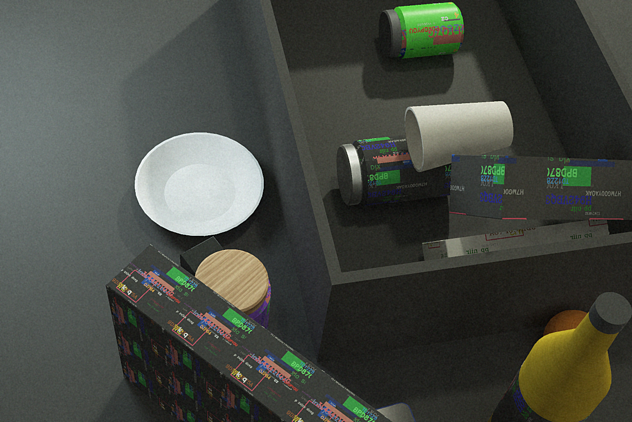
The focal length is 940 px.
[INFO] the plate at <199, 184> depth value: 116 cm
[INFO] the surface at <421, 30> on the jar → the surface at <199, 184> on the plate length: 36.8 cm
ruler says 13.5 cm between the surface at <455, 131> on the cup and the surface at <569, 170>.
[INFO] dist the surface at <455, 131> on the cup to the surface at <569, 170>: 13.5 cm
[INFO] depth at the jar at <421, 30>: 126.4 cm
